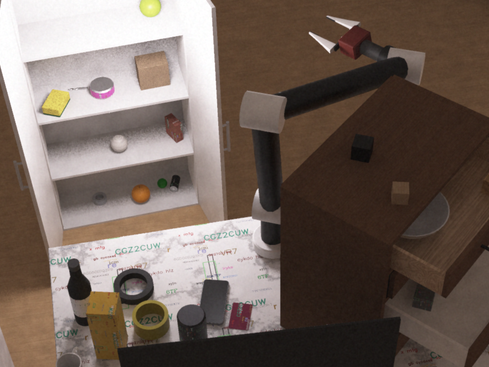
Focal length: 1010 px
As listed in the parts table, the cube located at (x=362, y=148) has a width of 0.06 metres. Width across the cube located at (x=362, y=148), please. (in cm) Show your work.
True size = 6.0 cm (from the question)
So the width is 6.0 cm.
